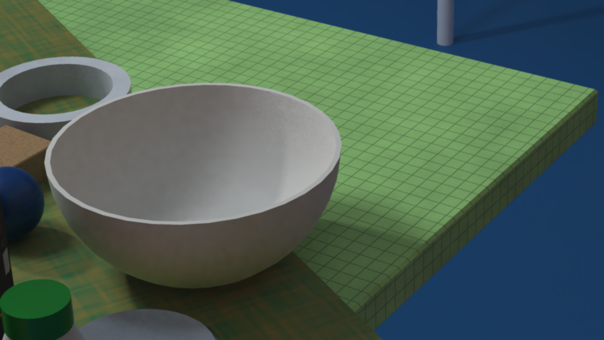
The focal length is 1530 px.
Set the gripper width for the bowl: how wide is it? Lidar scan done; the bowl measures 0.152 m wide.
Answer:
0.152 m.
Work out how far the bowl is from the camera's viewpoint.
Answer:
0.917 m.
